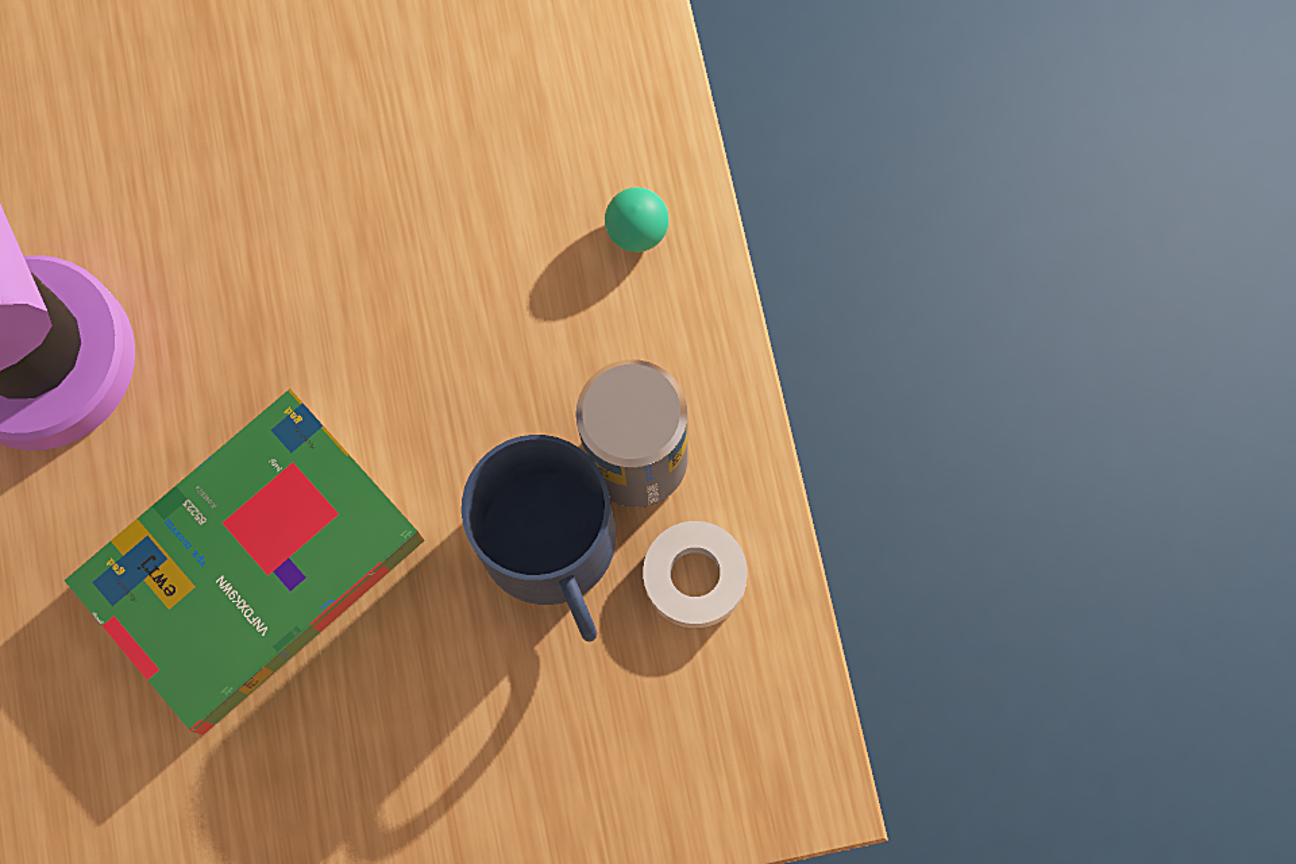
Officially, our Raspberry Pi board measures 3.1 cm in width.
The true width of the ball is 4.2 cm.
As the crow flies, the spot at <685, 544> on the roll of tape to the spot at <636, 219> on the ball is 21.4 cm.
